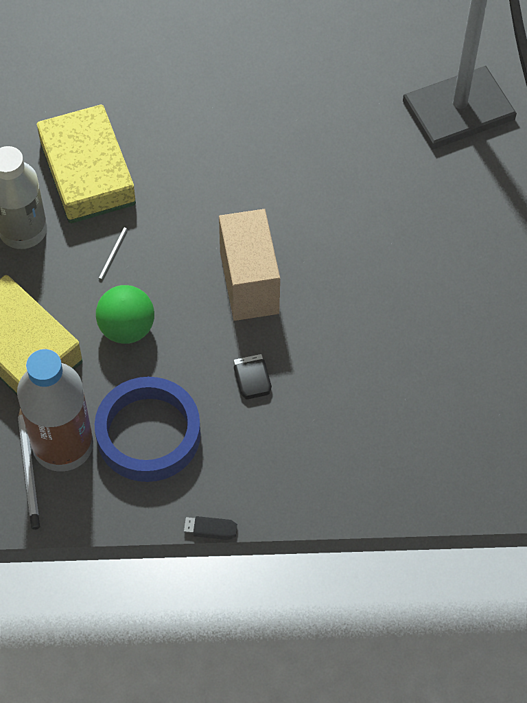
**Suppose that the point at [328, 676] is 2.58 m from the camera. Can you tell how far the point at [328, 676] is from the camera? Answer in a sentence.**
The point at [328, 676] sits 2.58 m from the camera.

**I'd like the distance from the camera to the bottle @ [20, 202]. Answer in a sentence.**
The bottle @ [20, 202] sits 1.78 m from the camera.

